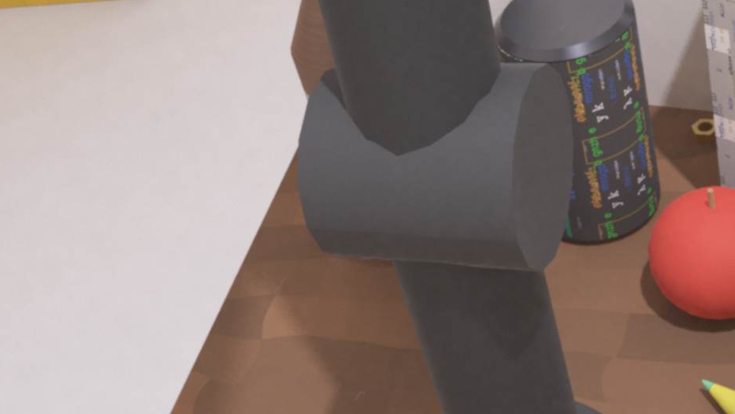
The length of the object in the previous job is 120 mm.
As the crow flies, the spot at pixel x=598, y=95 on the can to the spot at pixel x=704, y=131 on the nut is 131 mm.
